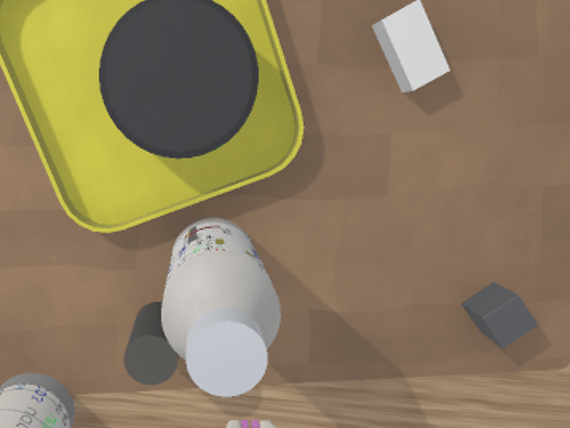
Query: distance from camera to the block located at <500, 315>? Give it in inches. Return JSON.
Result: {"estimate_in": 13}
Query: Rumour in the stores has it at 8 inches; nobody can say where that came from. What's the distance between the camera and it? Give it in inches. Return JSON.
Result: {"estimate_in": 13}
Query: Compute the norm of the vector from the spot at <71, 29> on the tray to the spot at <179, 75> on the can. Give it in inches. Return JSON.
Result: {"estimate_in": 3}
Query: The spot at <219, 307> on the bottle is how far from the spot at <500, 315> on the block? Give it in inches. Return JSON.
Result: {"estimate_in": 8}
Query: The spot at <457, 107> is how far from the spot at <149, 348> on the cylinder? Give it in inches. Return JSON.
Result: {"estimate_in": 9}
